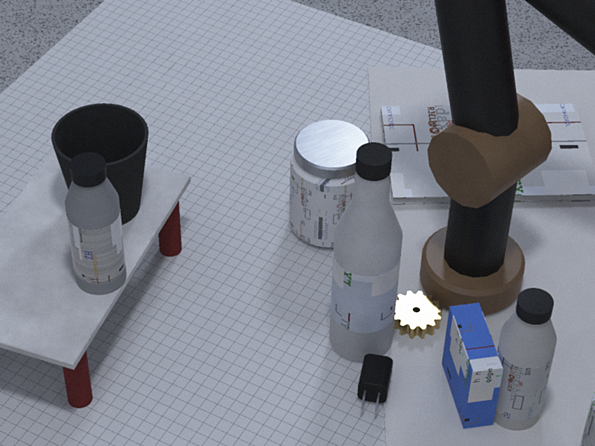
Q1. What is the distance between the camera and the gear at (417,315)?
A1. about 131.7 cm

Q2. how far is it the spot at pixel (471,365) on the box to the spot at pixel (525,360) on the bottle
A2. about 4.6 cm

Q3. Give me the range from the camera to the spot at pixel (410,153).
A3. about 149 cm

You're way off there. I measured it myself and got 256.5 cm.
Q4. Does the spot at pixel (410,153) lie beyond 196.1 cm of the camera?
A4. yes

